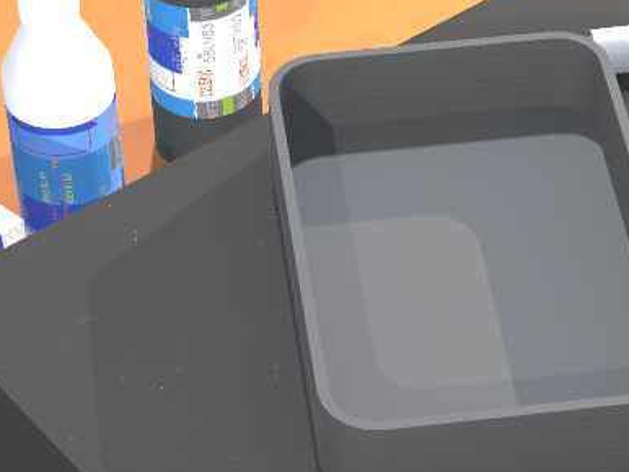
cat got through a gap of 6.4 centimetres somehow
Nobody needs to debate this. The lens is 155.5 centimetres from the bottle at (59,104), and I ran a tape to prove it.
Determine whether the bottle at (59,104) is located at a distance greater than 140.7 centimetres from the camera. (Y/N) Y
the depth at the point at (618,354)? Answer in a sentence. The camera is 110.7 centimetres from the point at (618,354).
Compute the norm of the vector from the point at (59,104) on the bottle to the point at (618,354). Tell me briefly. Straight line: 54.5 centimetres.
